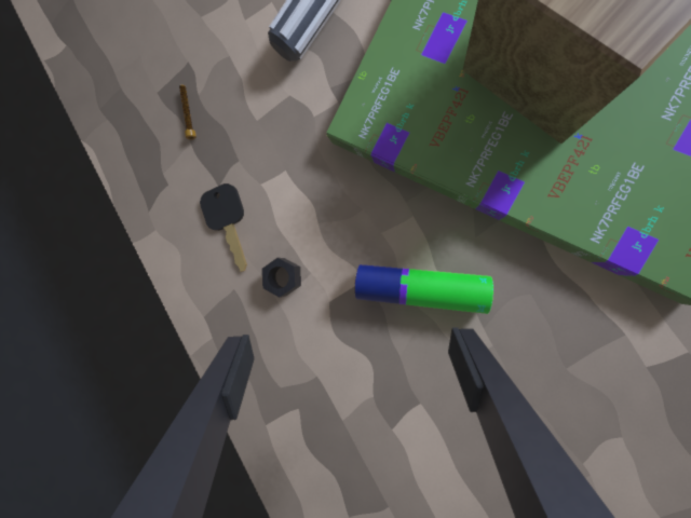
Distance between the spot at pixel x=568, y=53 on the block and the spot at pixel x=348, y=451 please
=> Around 20.2 centimetres.
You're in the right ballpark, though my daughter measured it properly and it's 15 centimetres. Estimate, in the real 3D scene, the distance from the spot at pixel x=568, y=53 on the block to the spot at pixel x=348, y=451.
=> 15 centimetres.
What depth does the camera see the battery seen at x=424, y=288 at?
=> Around 11.9 centimetres.
